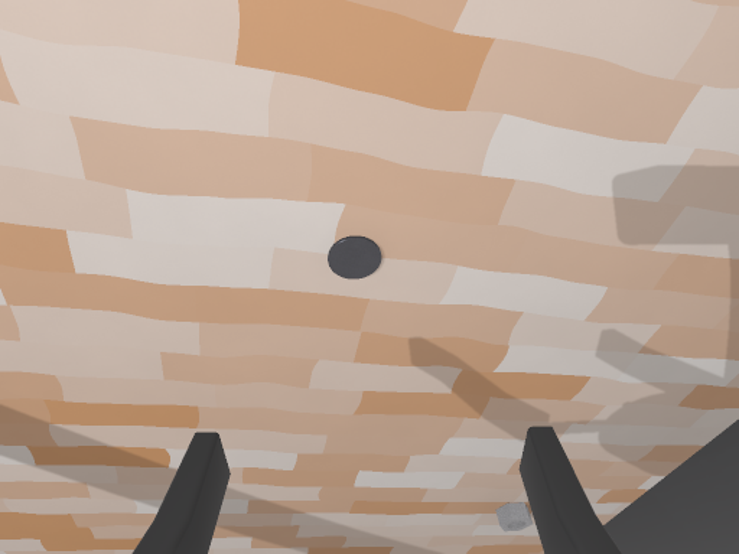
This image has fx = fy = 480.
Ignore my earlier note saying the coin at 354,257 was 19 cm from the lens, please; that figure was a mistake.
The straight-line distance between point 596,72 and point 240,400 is 24 cm.
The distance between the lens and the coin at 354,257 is 21.3 cm.
